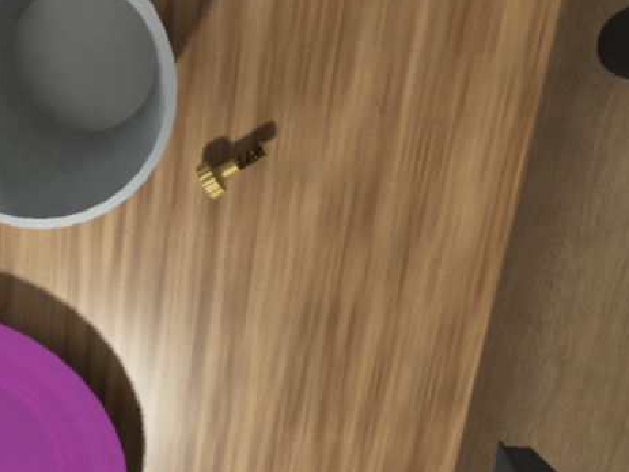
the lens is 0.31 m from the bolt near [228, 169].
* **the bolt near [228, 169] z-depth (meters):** 0.31
